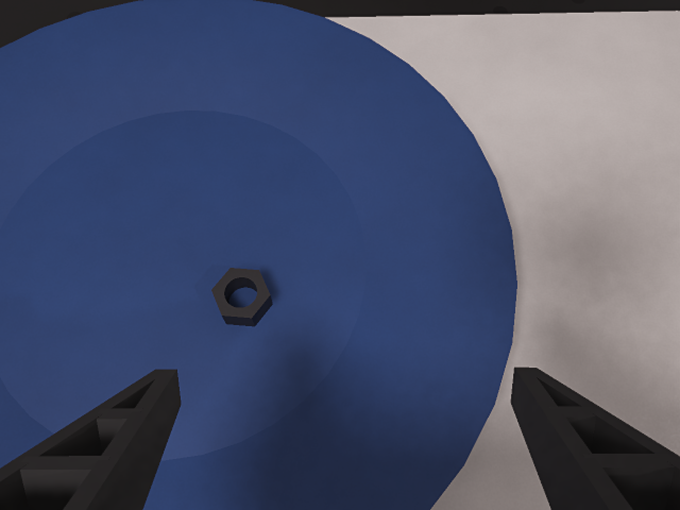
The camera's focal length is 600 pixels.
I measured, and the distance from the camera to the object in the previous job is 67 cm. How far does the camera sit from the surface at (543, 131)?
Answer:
around 27.2 cm
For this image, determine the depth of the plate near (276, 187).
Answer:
around 25.3 cm
